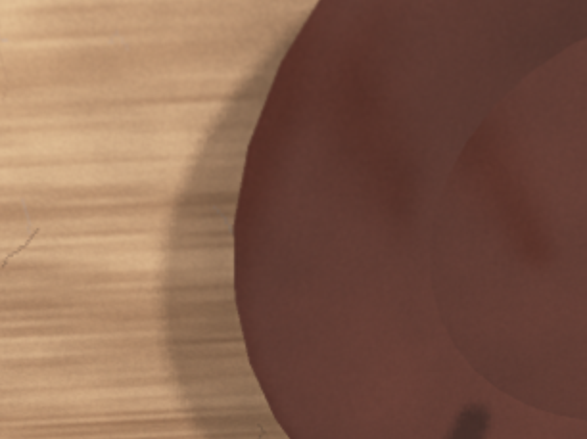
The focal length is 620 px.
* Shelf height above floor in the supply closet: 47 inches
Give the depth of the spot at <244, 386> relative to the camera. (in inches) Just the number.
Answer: 5.2
